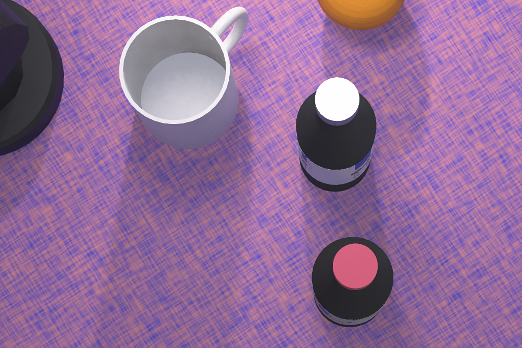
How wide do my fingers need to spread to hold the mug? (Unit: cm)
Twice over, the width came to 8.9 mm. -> Roughly 8.9 cm. The 8.9 mm figure must have the wrong number or unit.
